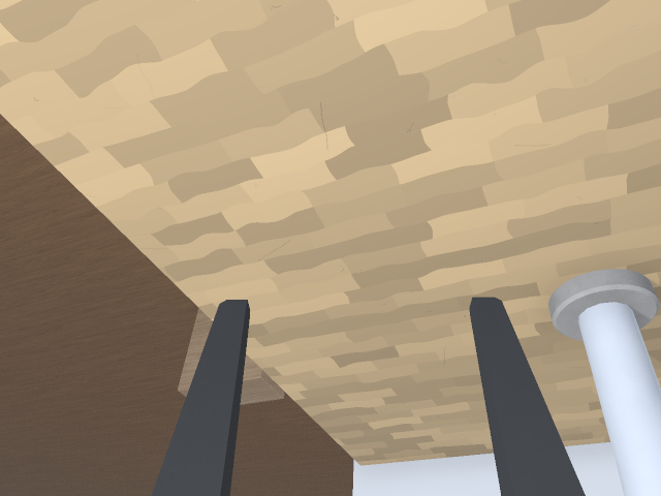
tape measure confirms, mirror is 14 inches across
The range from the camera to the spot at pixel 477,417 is 28 inches.
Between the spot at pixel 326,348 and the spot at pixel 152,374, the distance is 90 inches.
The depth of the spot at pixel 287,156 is 16 inches.
